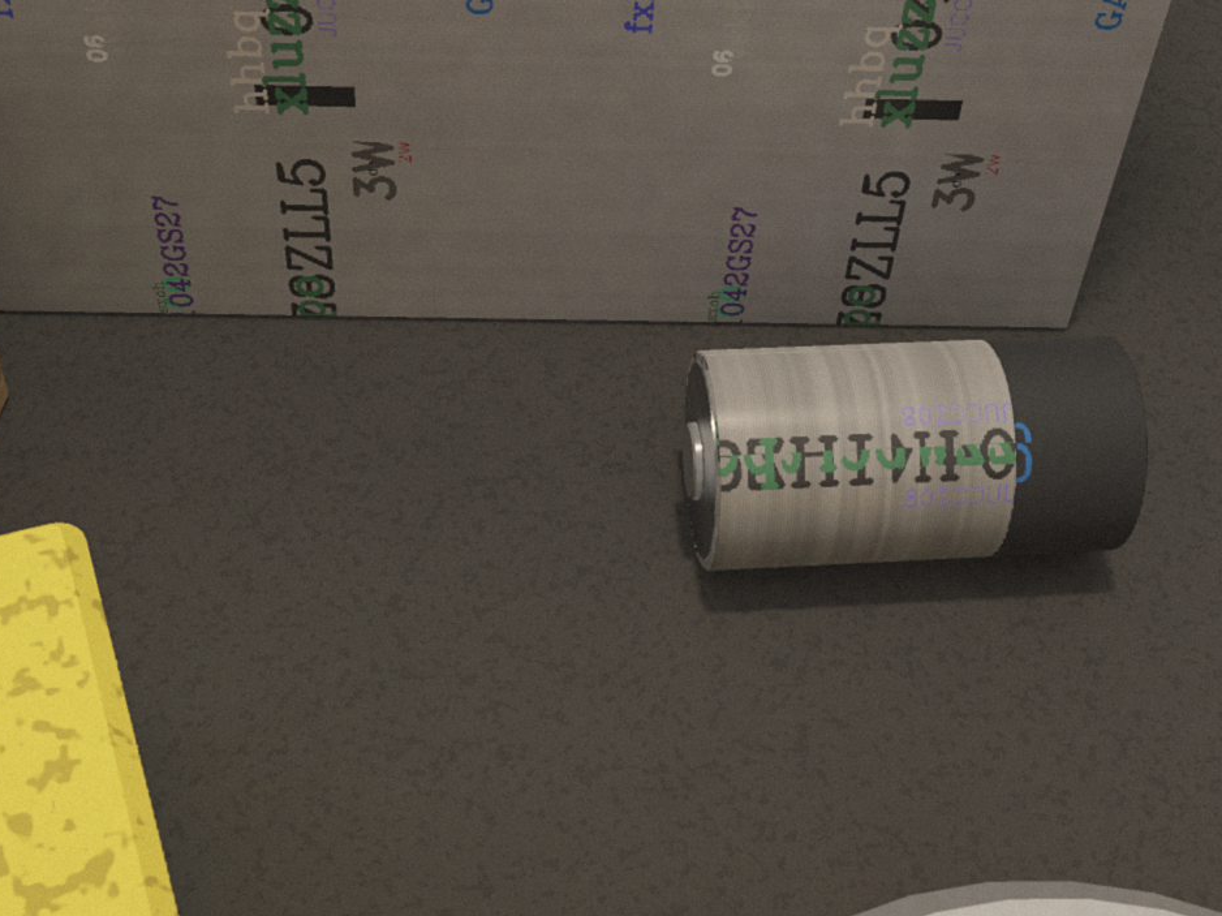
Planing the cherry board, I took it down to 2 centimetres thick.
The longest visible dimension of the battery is 5 centimetres.
